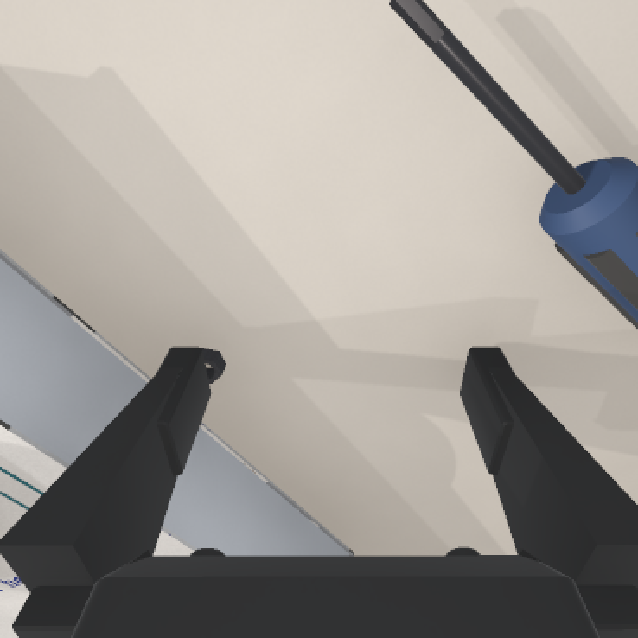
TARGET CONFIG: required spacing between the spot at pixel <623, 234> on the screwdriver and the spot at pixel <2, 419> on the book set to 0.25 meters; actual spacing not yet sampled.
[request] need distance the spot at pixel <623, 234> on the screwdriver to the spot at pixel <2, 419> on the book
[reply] roughly 0.139 meters
